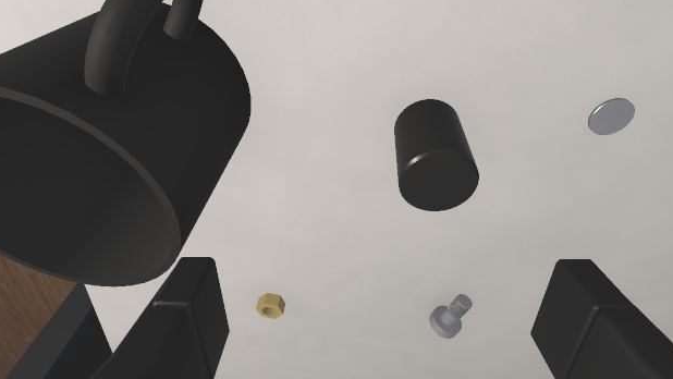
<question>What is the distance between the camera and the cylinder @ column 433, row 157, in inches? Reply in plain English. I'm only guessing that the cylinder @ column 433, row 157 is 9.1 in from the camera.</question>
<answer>Around 5.6 in.</answer>
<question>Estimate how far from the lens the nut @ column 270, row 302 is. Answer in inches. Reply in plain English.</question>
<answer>I'd estimate 11.2 in.</answer>
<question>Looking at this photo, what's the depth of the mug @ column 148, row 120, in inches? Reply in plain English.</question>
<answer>That's 4.4 in.</answer>
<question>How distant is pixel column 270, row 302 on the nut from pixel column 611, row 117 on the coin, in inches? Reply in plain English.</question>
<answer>The distance is about 9.7 in.</answer>
